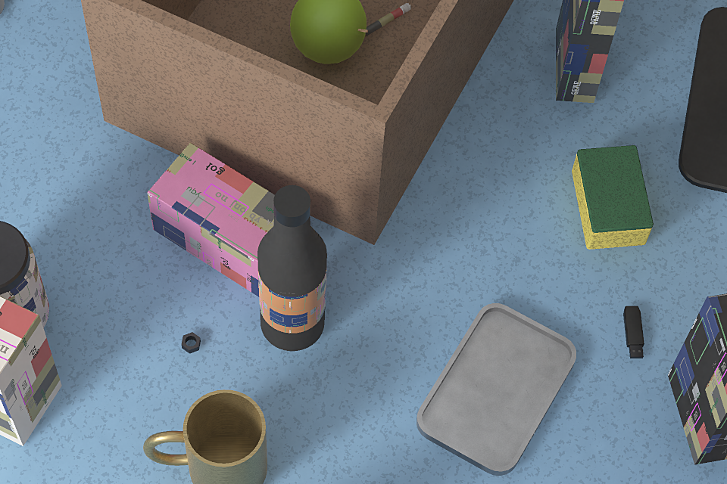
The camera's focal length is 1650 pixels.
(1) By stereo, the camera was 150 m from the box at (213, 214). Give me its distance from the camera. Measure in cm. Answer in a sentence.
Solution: Roughly 151 centimetres. The 150 m figure must have the wrong number or unit.
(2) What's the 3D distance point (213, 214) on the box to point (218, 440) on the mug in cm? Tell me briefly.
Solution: Around 21 centimetres, point to point.
